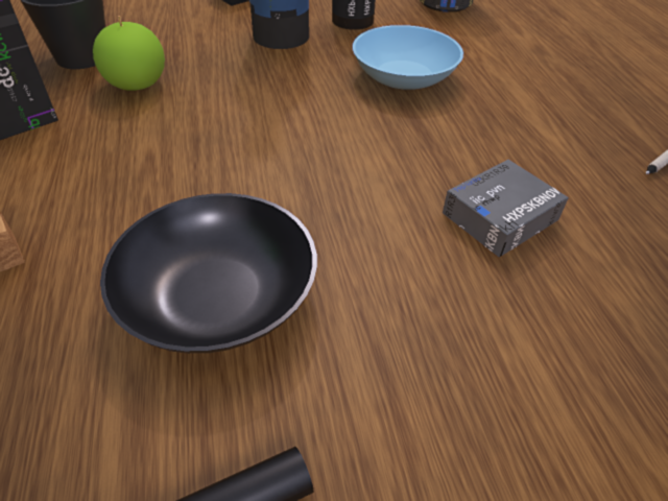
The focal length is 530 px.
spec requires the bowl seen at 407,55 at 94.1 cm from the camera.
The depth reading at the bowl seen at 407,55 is 66.8 cm.
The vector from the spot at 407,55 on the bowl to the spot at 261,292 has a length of 41.2 cm.
